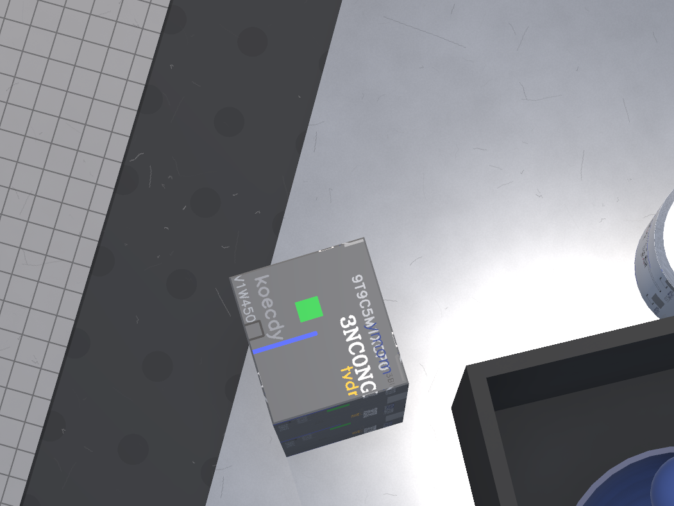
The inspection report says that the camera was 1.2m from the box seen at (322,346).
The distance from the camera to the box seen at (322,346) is 1.2m.
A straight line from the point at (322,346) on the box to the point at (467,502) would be 0.2m long.
